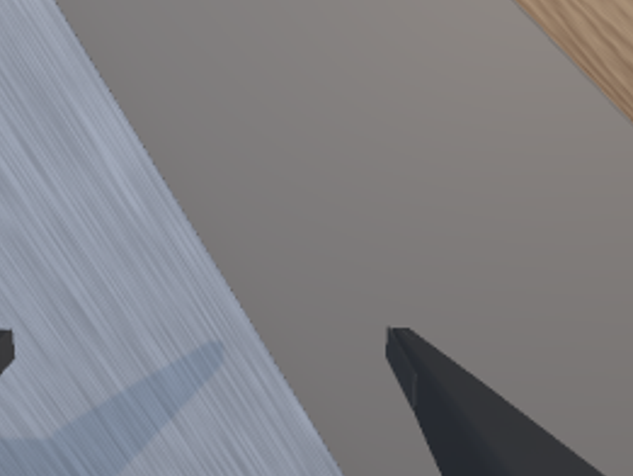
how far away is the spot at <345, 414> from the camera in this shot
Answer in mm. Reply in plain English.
Somewhere near 246 mm.
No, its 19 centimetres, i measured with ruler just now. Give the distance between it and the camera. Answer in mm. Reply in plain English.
It's 190 mm away.
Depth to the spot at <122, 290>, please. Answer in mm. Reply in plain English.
That's 167 mm.
